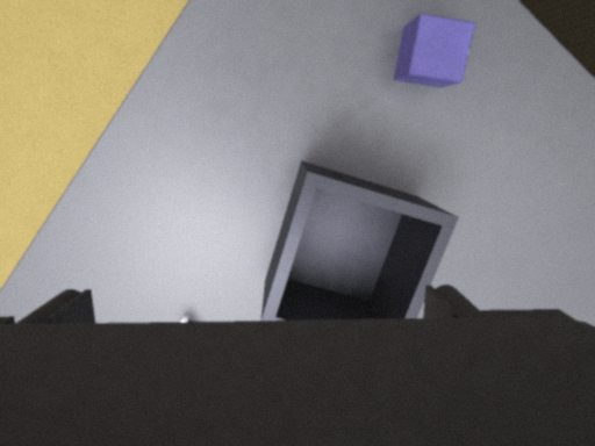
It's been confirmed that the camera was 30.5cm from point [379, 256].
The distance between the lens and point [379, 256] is 30.5cm.
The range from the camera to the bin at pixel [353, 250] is 30.3cm.
